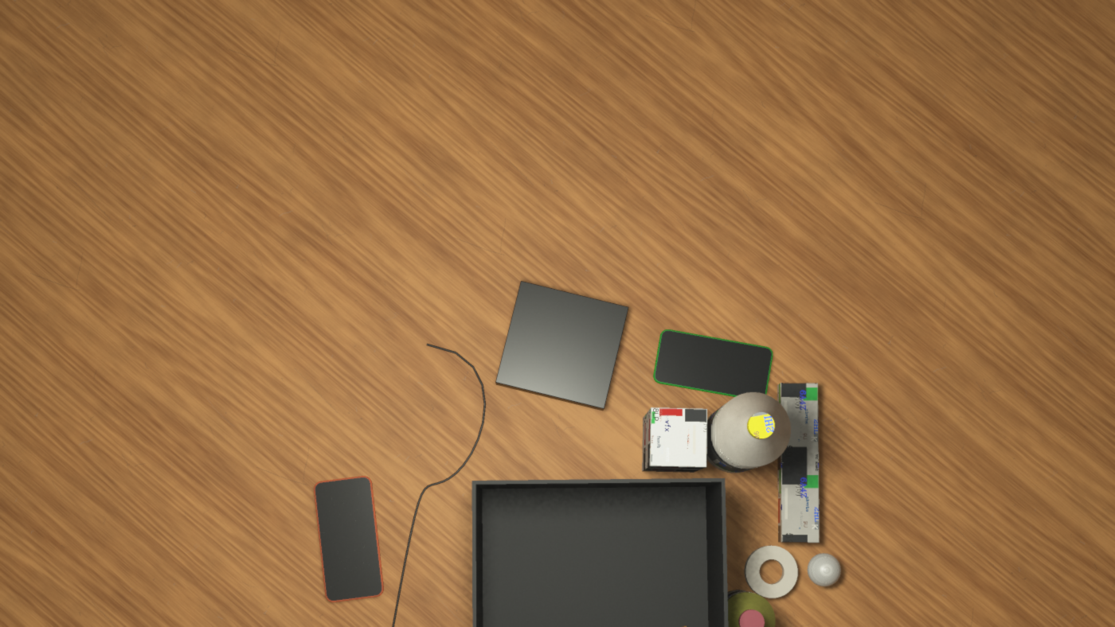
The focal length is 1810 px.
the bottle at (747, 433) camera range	2.09 m.
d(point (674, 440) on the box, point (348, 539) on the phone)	0.47 m.
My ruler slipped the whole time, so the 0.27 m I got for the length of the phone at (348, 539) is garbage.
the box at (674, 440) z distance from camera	2.18 m.
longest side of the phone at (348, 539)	0.16 m.
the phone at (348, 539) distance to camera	2.35 m.
